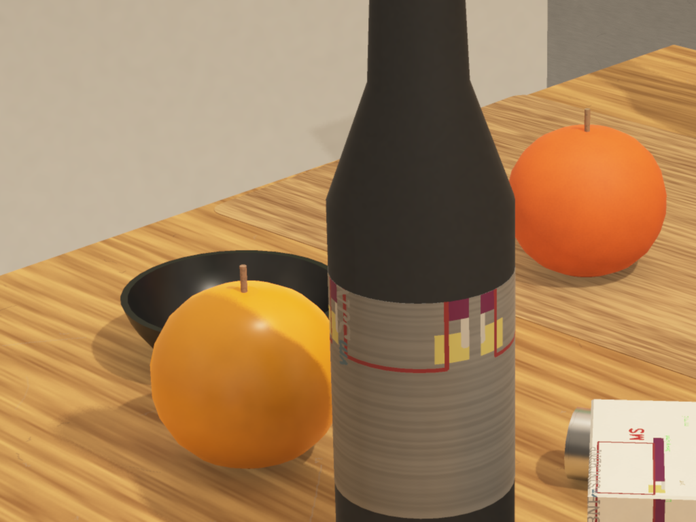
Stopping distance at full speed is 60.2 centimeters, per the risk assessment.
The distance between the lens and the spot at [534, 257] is 100.8 centimeters.
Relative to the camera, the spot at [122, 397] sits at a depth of 91.7 centimeters.
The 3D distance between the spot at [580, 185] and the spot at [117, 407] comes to 22.3 centimeters.
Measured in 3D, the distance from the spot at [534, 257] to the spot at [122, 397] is 20.2 centimeters.
